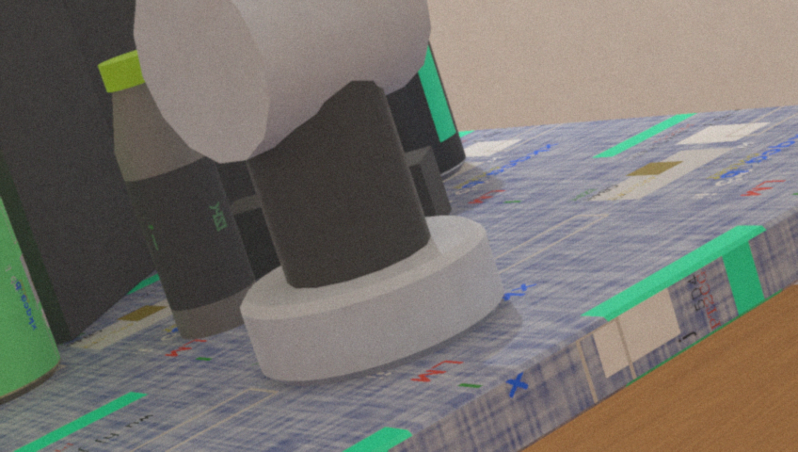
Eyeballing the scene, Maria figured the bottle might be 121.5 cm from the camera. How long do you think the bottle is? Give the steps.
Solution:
Depth: about 87.1 cm
Opposite edges: (127, 54), (226, 330)
Apparent size = sqrt((226 - 127)^2 + (330 - 54)^2) = 293 px
Focal length: about 1870 px
Real size = depth * apparent size / focal length = 87.1 * 293 / 1870 = 13.6 cm
